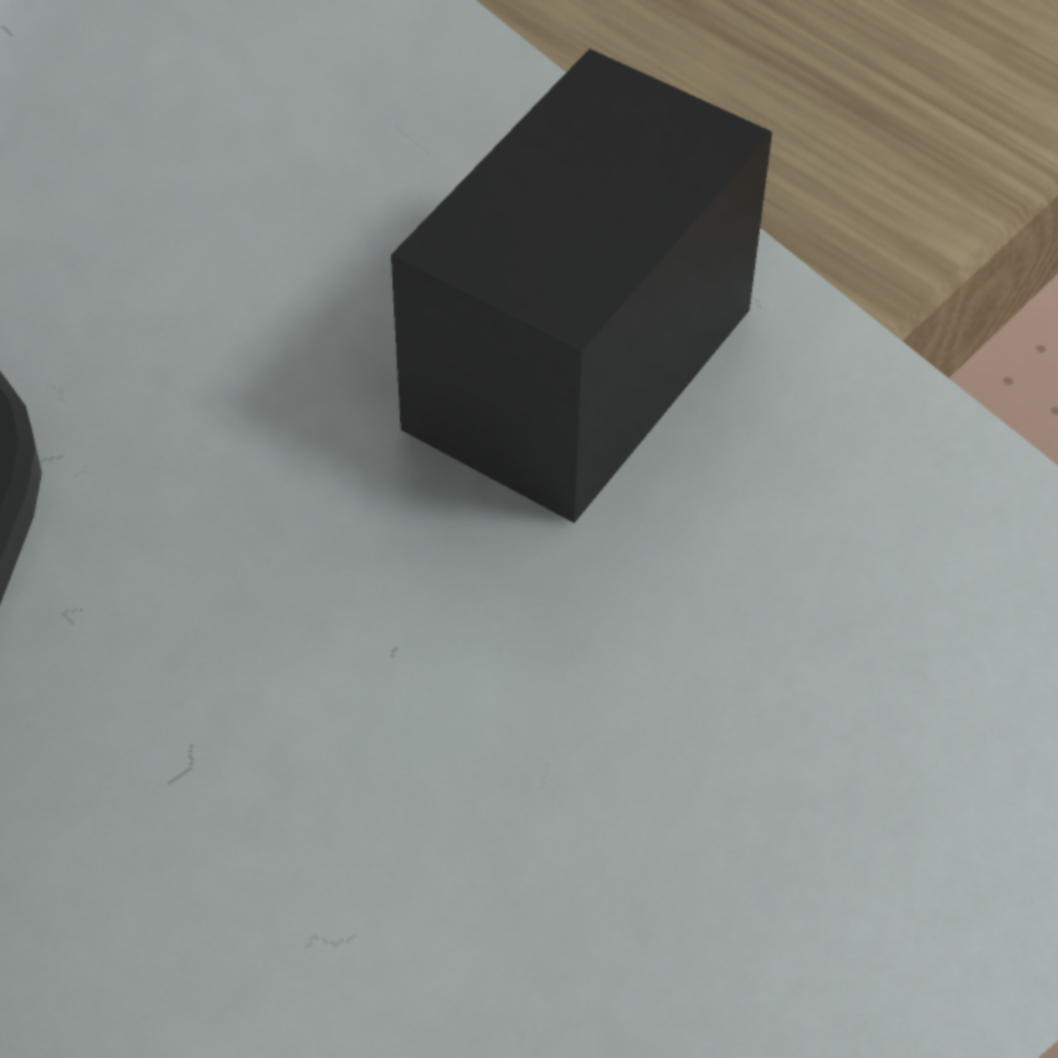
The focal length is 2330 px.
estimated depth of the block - 313 millimeters
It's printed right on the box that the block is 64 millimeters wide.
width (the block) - 64 millimeters
